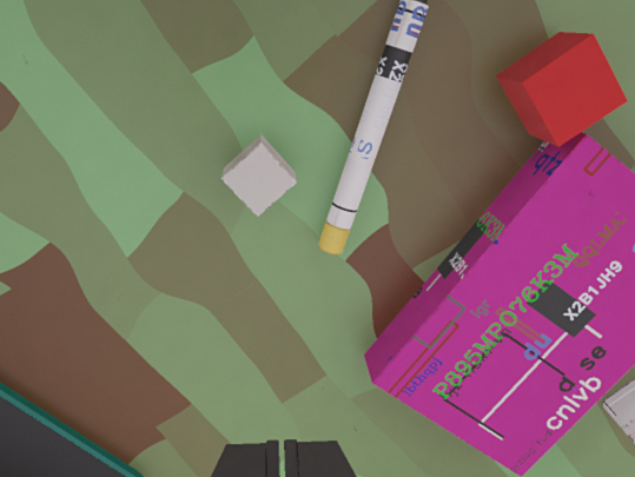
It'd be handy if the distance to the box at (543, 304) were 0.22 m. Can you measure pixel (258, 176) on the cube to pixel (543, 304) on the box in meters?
Straight line: 0.14 m.
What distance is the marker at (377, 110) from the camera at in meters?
Roughly 0.278 m from the viewpoint.
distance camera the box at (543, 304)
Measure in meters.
I'd estimate 0.295 m.
